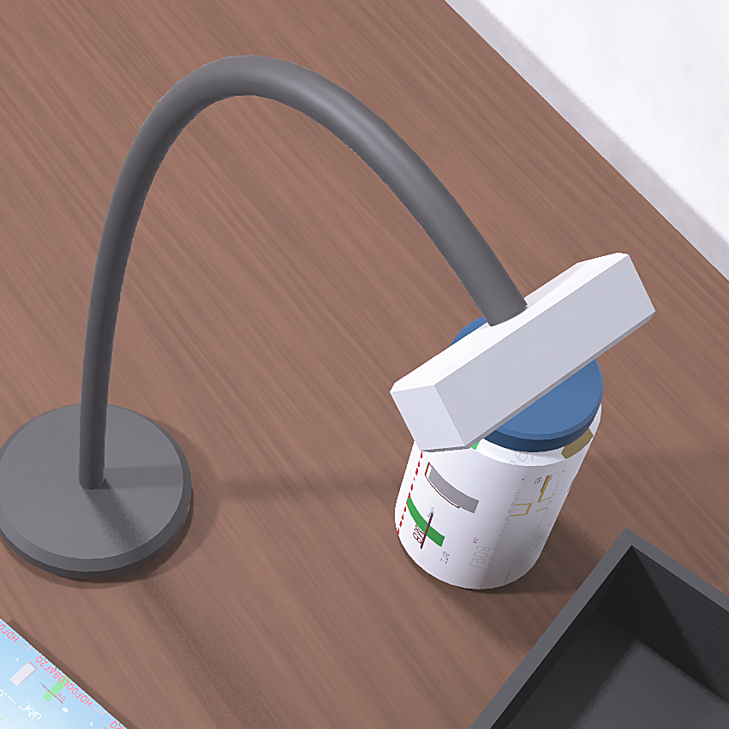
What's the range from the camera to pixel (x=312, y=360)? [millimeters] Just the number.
957
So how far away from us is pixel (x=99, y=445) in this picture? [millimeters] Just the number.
823
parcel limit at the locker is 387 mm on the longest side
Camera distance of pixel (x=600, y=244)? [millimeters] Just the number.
1055
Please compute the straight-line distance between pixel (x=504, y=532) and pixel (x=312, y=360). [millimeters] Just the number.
198
